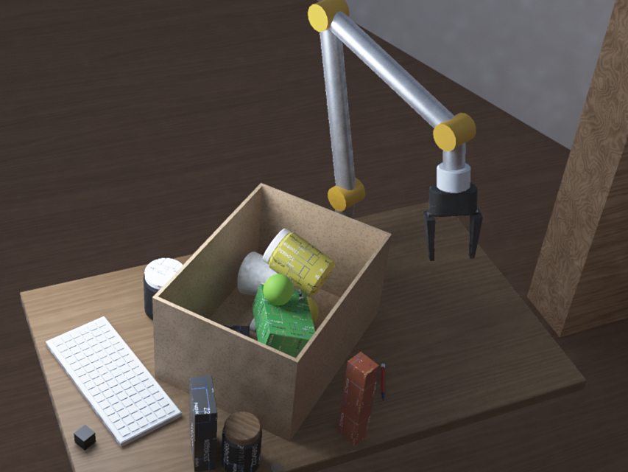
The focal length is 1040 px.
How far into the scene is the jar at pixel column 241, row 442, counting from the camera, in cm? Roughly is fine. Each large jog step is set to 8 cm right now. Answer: 181 cm
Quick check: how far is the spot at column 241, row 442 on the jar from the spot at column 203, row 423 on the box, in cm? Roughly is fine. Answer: 8 cm
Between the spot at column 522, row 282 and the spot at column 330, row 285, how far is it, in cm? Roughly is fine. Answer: 166 cm
